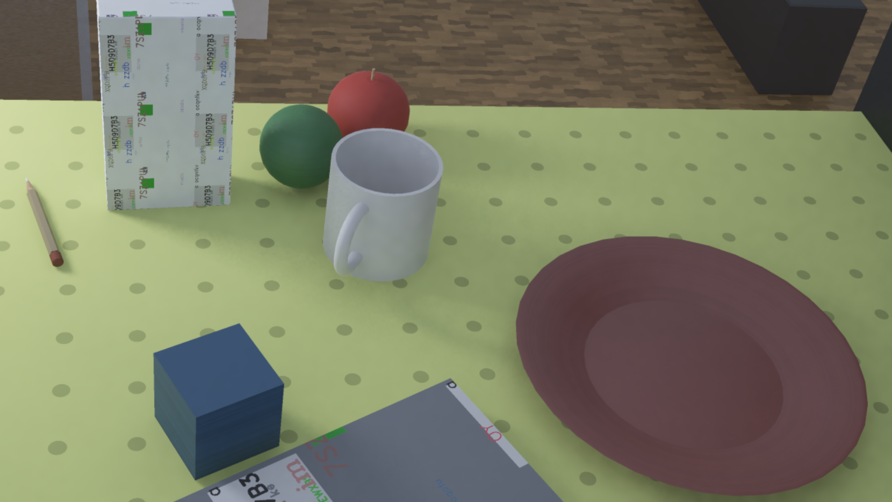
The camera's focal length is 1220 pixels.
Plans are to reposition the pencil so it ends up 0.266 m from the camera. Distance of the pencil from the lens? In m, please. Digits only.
0.896
